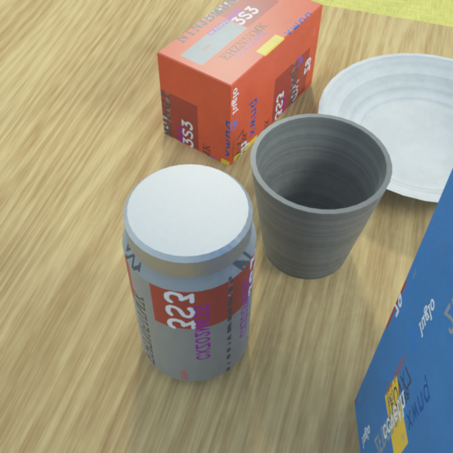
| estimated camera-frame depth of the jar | 10.1 inches |
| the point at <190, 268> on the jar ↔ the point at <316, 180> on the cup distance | 6.5 inches |
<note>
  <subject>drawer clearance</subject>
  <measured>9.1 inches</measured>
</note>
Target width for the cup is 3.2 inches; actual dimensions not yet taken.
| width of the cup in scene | 2.9 inches |
